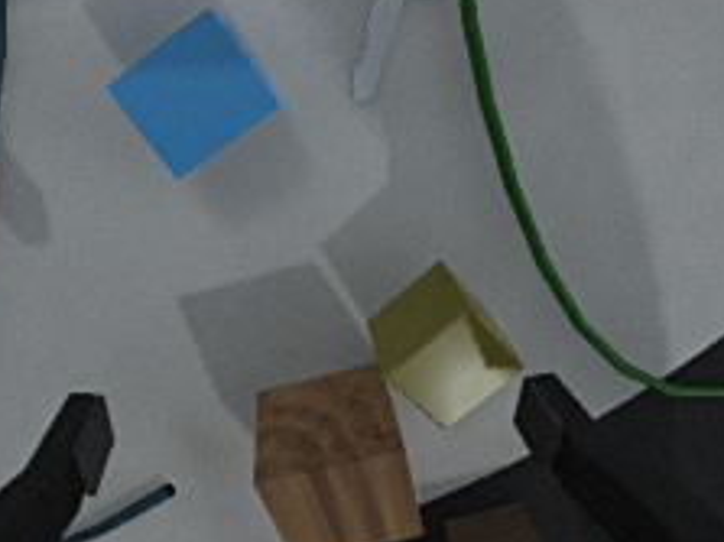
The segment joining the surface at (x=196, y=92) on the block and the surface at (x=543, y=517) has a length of 24 cm.
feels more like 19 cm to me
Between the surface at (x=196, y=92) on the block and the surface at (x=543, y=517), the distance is 24 cm.
